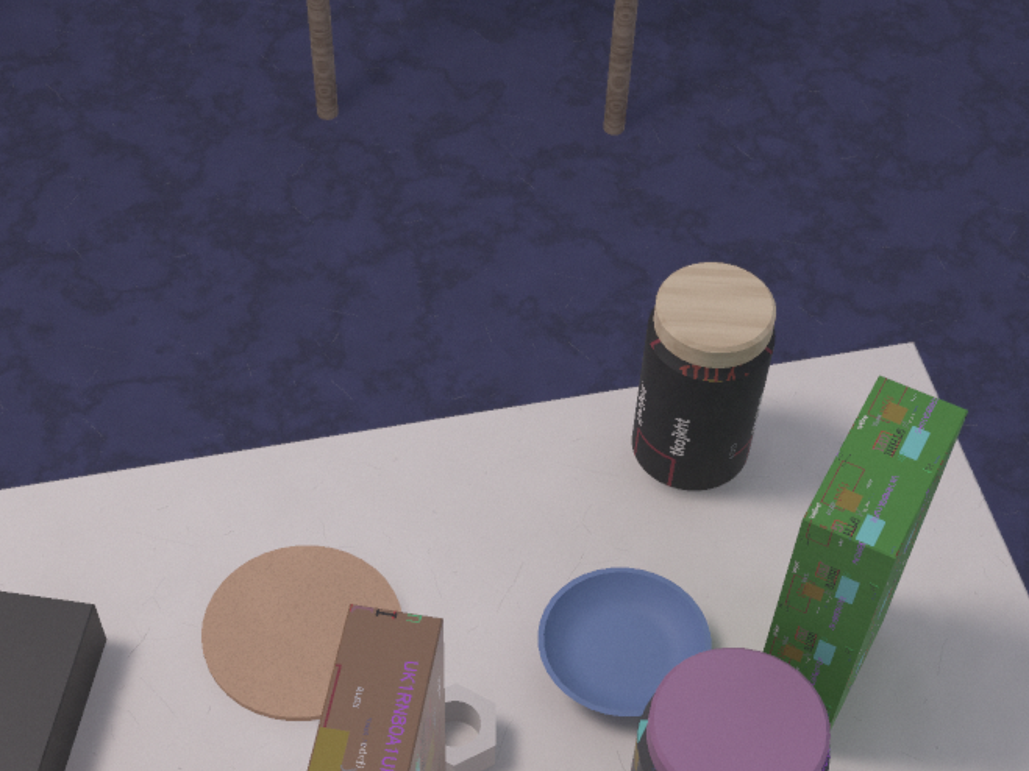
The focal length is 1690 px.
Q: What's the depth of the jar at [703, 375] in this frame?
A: 81.6 centimetres
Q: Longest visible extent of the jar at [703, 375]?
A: 12.1 centimetres
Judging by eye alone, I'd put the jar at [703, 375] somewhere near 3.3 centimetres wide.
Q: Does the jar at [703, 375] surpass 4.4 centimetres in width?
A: yep
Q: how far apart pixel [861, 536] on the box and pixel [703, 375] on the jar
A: 16.9 centimetres
